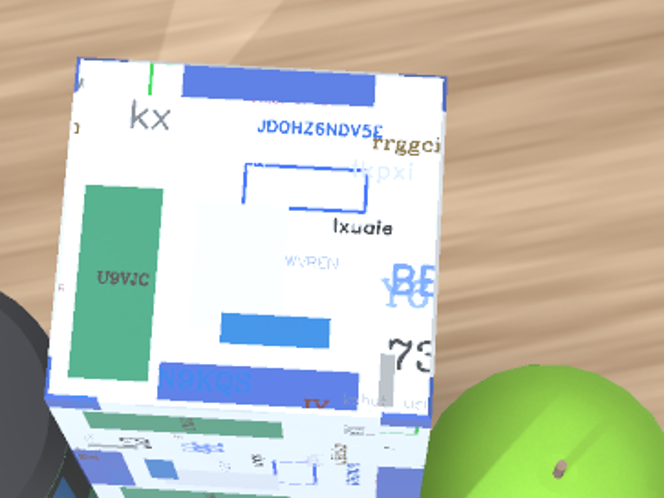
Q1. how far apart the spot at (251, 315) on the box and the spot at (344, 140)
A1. 3.7 cm

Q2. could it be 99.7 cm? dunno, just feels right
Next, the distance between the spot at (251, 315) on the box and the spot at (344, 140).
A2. 3.7 cm

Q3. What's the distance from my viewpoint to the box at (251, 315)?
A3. 41.2 cm

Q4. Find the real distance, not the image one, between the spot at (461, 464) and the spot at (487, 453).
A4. 0.7 cm

